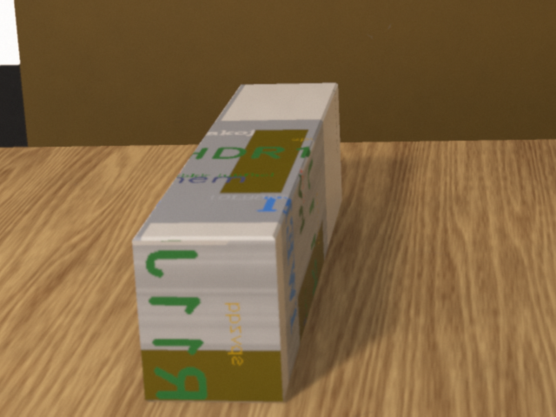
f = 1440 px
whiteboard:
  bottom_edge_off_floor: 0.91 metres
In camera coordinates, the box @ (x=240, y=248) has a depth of 0.37 metres.
